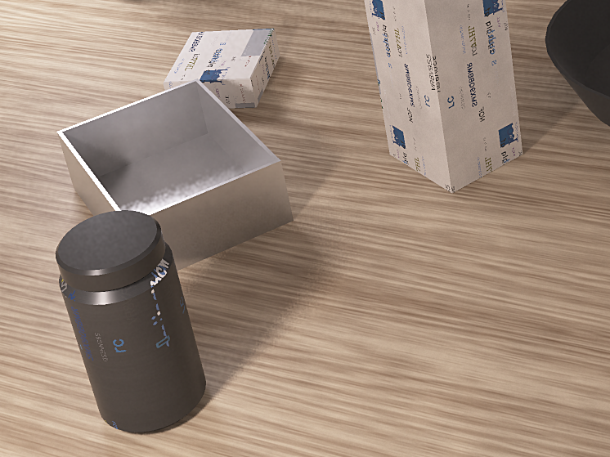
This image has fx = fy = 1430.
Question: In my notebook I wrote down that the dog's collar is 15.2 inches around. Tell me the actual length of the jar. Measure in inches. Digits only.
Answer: 5.1

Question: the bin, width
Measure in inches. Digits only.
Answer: 5.4

